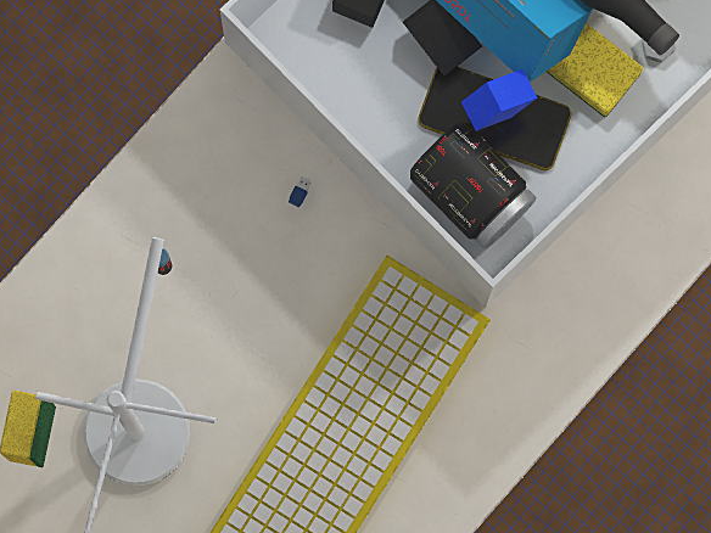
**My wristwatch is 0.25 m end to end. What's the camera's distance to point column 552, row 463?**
4.25 m

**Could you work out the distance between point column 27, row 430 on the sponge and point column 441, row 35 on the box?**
0.62 m

